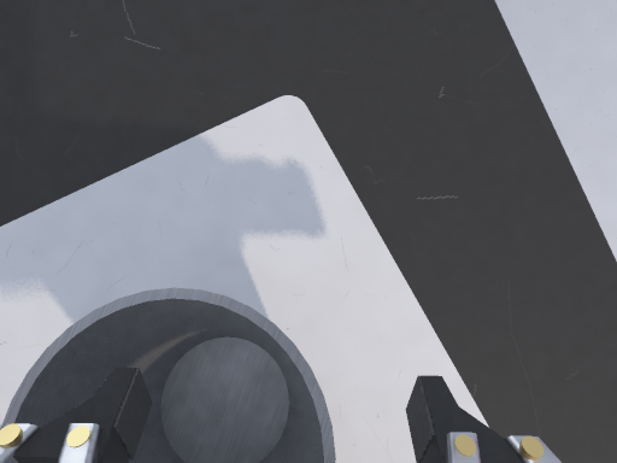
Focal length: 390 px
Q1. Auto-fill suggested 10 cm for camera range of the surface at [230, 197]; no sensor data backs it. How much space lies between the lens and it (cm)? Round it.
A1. About 20 cm

